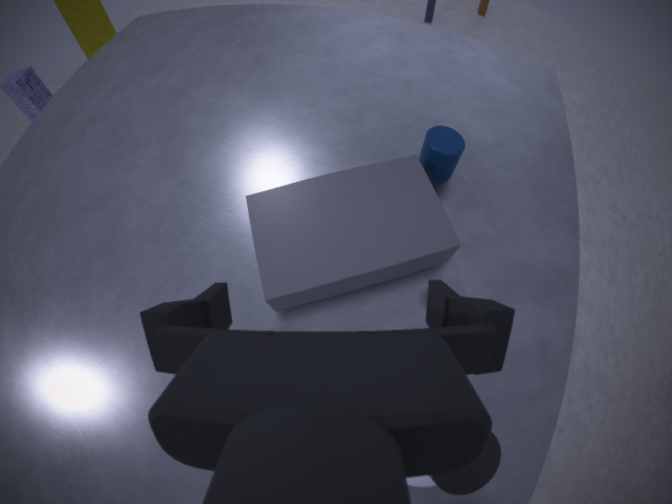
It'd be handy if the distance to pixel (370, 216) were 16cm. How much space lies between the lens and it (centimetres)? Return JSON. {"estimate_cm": 27.7}
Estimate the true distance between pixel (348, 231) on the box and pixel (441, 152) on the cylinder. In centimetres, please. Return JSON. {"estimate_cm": 13}
